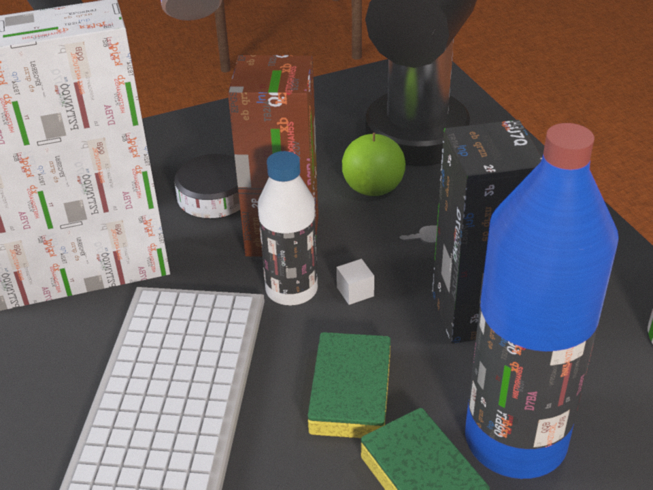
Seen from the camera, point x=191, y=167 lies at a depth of 1048 mm.
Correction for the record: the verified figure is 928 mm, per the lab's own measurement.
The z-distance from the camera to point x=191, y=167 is 928 mm.
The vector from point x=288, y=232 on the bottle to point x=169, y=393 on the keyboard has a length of 162 mm.
